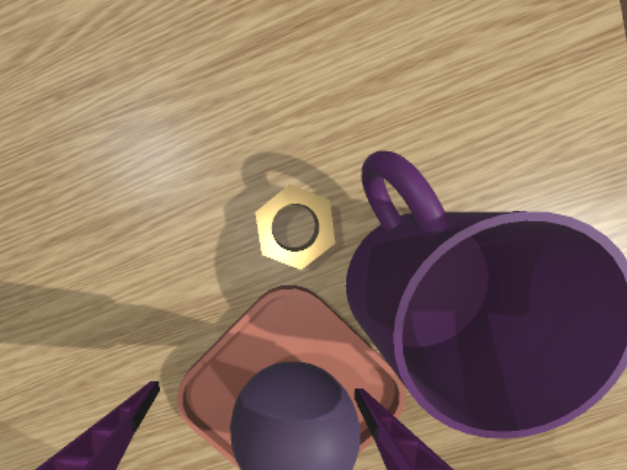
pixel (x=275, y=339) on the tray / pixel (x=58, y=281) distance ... 14 cm
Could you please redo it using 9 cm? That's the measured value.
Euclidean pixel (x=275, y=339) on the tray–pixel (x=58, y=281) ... 9 cm
